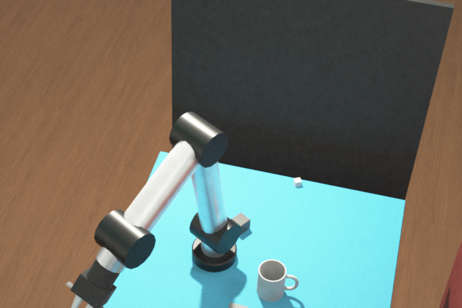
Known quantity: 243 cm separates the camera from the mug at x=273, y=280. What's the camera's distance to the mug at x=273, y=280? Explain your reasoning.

Distance from the camera = 243.0 cm, as given
So the depth is 243.0 cm.
